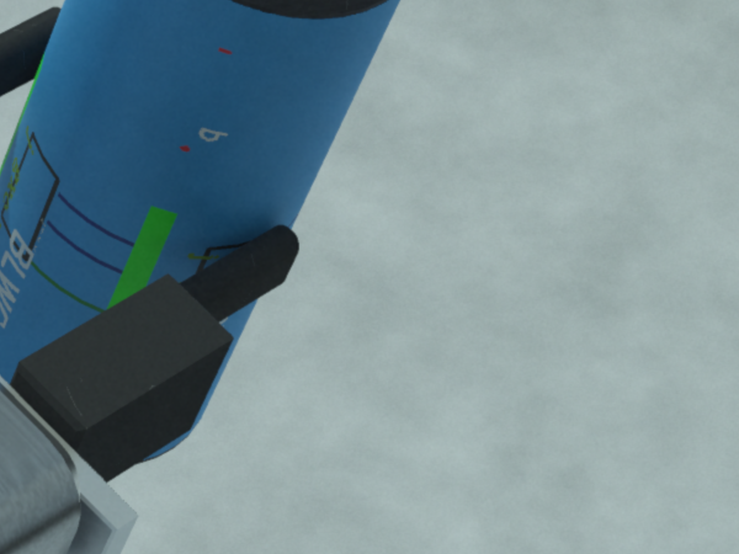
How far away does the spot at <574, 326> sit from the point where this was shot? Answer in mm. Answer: About 1664 millimetres.
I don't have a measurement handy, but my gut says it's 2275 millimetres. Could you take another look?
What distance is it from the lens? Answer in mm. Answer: About 1664 millimetres.
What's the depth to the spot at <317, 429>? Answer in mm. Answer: About 1626 millimetres.
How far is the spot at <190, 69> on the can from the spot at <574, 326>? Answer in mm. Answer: About 1041 millimetres.
